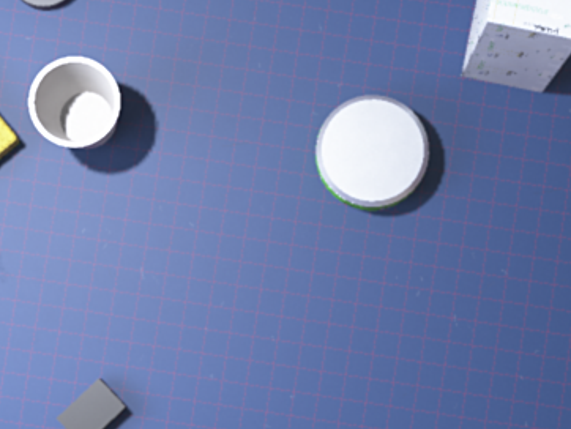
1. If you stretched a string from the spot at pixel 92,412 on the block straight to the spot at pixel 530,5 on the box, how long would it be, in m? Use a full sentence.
Going straight from the spot at pixel 92,412 on the block to the spot at pixel 530,5 on the box covers 0.46 m.
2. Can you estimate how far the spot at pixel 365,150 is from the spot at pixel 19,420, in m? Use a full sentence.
A straight line from the spot at pixel 19,420 to the spot at pixel 365,150 would be 0.33 m long.
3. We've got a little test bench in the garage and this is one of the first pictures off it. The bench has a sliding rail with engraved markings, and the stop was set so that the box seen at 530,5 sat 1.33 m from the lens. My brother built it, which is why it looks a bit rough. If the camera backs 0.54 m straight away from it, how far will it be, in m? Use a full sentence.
Going by the figure you gave, it's 1.87 m.
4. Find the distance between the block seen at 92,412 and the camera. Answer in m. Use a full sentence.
The scene depth at the block seen at 92,412 is 1.5 m.
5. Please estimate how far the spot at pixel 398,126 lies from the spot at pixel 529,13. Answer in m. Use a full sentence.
A string stretched from the spot at pixel 398,126 to the spot at pixel 529,13 would measure 0.2 m.
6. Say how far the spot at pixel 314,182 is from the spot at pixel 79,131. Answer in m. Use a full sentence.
A string stretched from the spot at pixel 314,182 to the spot at pixel 79,131 would measure 0.19 m.
